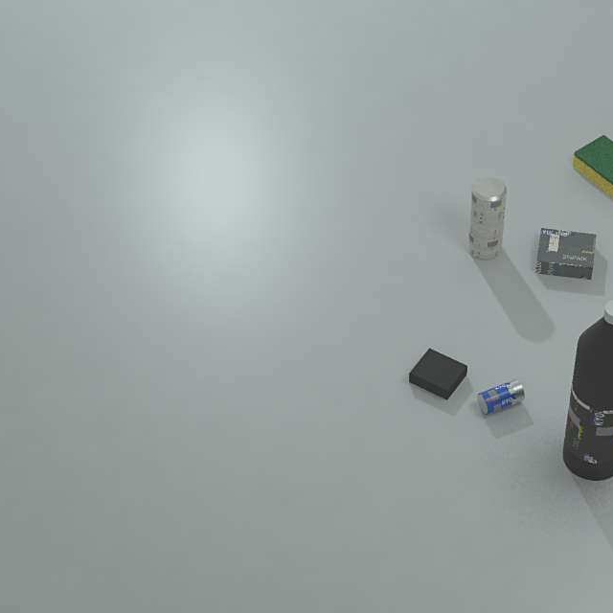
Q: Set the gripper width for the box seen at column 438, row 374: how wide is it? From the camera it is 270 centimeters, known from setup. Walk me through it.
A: Distance = 270.0 cm (given)
Edge pixels: (417, 363), (459, 383)
Span in the image = √((459 − 417)² + (383 − 363)²) = 47 px
Focal length ≈ 1860 px
Physical span = distance × span in the image ÷ focal length = 270.0 × 47 ÷ 1860 = 6.8 cm
